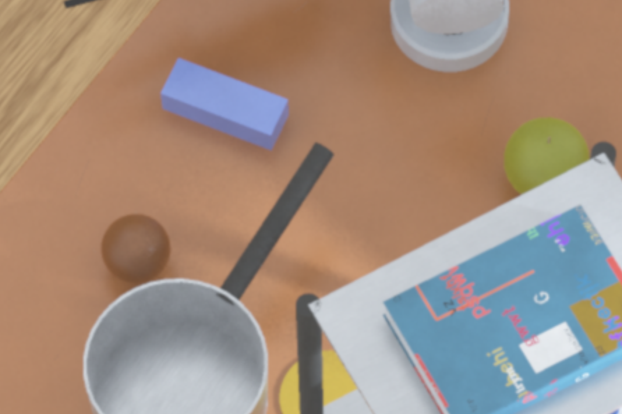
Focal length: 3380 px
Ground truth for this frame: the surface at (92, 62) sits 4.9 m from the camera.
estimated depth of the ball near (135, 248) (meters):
3.8
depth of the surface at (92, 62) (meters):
4.9
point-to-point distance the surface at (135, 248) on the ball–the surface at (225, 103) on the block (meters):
0.2
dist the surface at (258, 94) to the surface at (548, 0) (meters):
0.4
